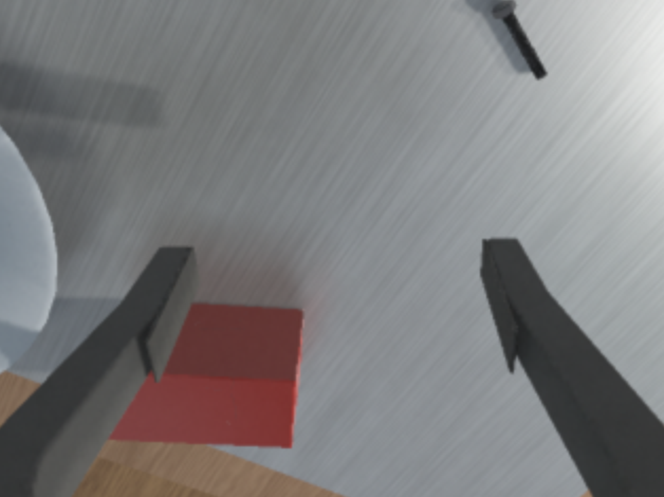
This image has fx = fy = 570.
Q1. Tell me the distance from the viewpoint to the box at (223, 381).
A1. 24cm

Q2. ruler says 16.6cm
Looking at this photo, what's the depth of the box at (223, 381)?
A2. 16.6cm

